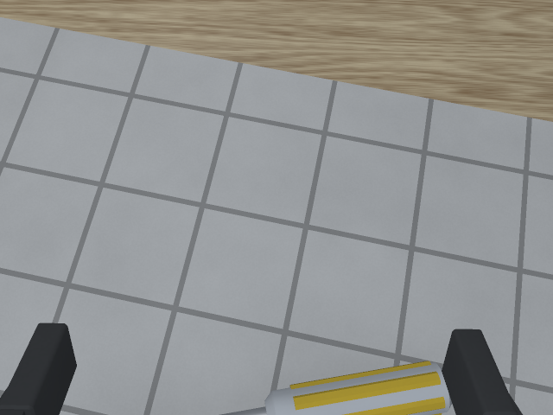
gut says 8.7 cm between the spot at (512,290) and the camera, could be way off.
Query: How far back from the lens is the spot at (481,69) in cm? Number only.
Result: 26.9
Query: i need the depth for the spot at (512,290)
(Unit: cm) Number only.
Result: 23.2
